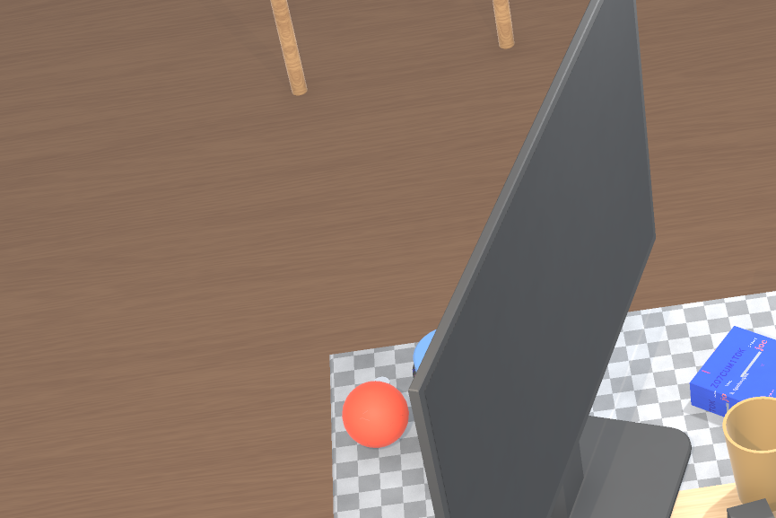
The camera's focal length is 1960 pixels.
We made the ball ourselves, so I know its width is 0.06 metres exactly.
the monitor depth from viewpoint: 1.54 metres
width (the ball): 0.06 metres
